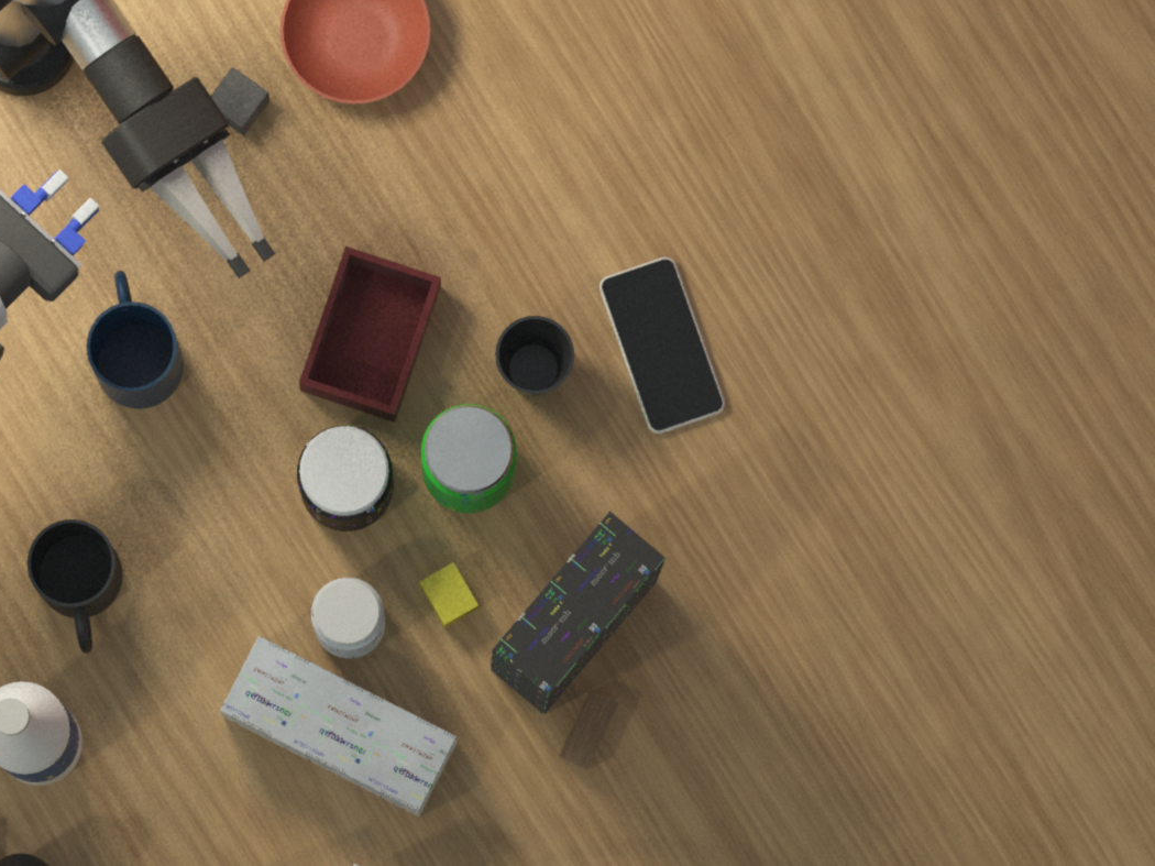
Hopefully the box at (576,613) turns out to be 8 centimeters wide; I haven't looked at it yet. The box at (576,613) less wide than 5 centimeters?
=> no
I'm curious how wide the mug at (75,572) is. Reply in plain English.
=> The physical width of the mug at (75,572) comes out to 7 centimeters.
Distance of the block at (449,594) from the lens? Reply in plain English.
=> The scene depth at the block at (449,594) is 455 centimeters.
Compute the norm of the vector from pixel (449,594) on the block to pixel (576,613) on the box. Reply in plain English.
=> A straight line from pixel (449,594) on the block to pixel (576,613) on the box would be 20 centimeters long.
